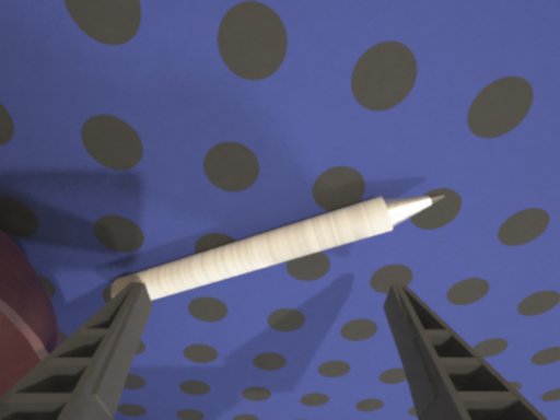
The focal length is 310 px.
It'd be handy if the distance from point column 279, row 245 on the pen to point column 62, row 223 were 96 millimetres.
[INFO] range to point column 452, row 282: 121 millimetres
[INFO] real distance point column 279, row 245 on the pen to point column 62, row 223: 73 millimetres
